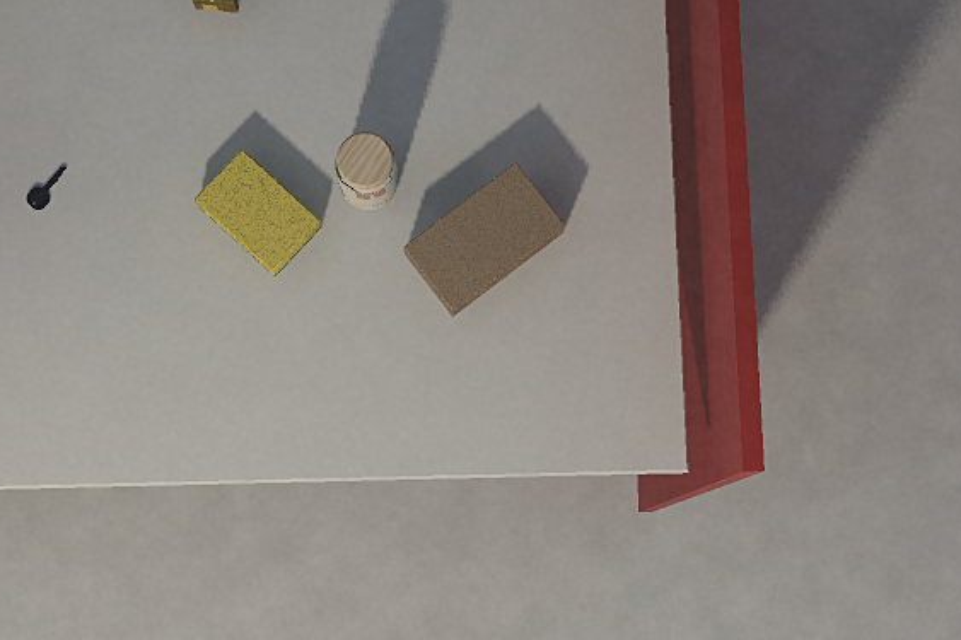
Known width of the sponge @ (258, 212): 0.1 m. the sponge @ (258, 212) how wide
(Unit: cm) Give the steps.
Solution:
Actual size: about 10.0 cm (as stated)
Answer: 10.0 cm
